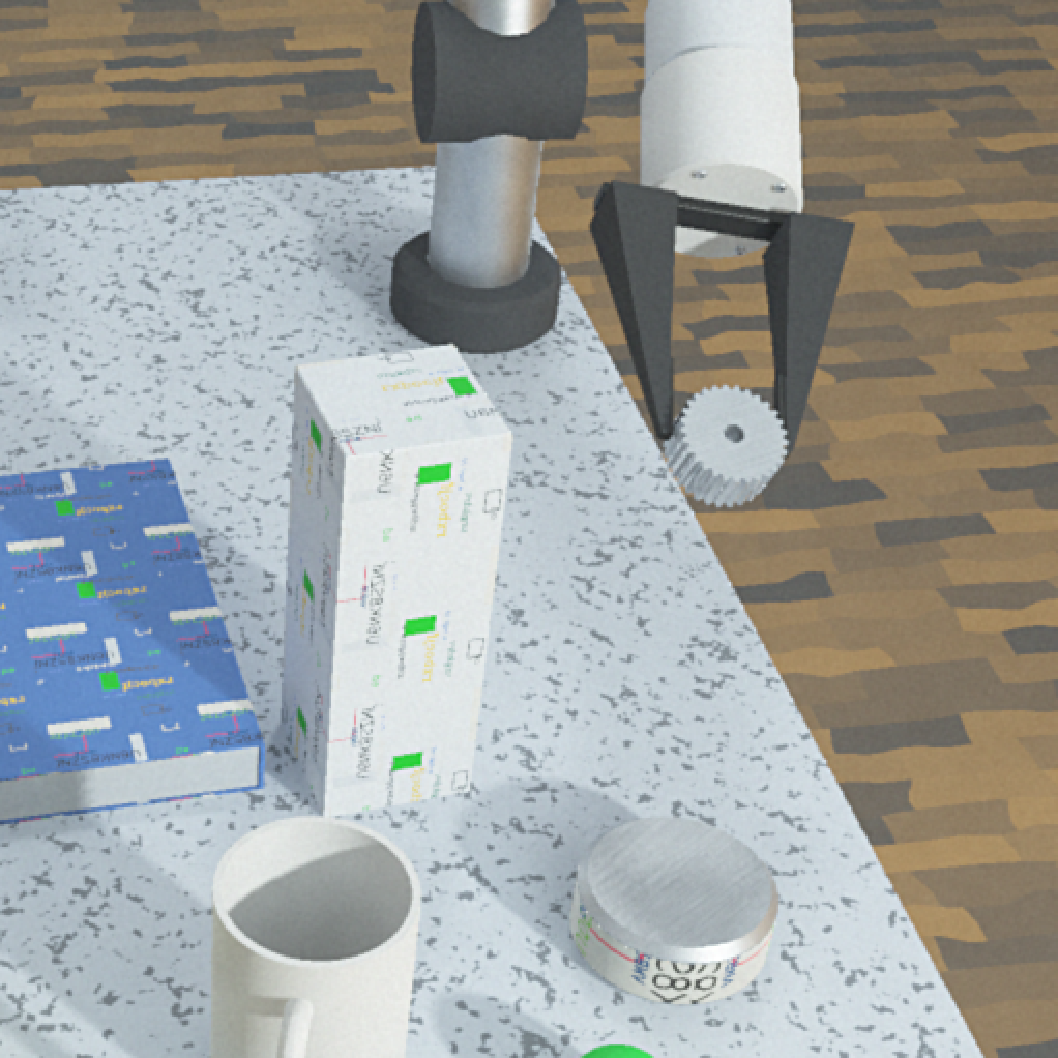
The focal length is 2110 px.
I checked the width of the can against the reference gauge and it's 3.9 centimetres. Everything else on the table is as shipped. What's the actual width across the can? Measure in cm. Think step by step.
Physical span ≈ 3.9 cm (given)
So the width is 3.9 cm.
